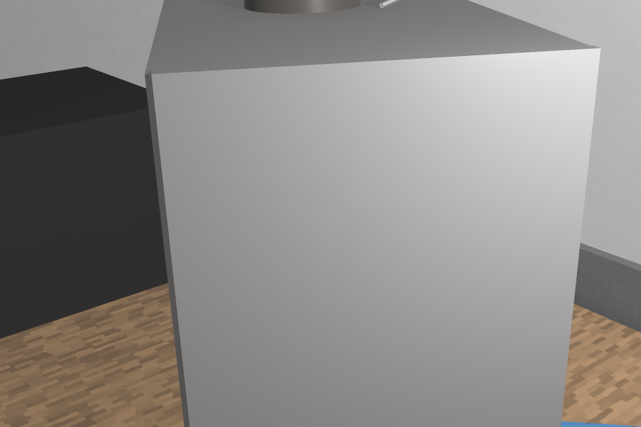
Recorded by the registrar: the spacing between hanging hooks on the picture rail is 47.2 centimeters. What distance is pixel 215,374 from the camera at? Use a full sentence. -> The camera sees pixel 215,374 at a depth of 45.1 centimeters.
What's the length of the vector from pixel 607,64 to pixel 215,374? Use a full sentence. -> A string stretched from pixel 607,64 to pixel 215,374 would measure 243.2 centimeters.
